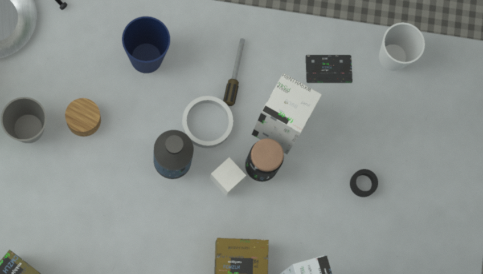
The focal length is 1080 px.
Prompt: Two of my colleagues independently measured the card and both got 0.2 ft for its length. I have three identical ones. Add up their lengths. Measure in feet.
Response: 0.6

